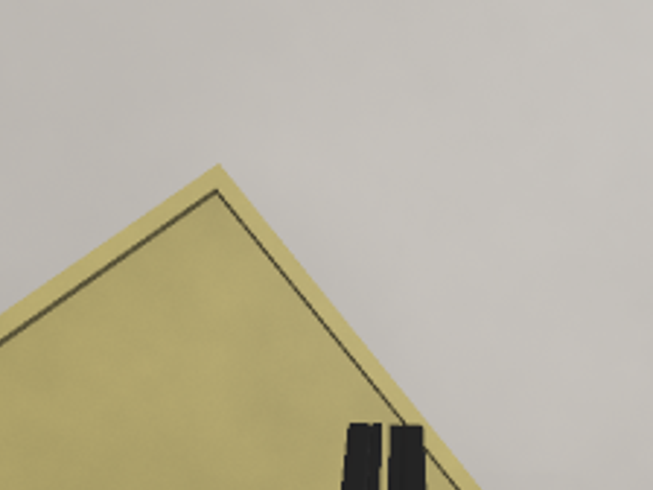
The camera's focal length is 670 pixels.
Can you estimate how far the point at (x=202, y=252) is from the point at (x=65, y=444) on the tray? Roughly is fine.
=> 7 centimetres
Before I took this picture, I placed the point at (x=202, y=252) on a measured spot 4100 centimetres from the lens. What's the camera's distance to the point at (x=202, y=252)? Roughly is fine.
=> About 23 centimetres, going by the photo. Is 4100 centimetres a typo?
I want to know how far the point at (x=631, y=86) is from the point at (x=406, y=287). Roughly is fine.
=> 13 centimetres
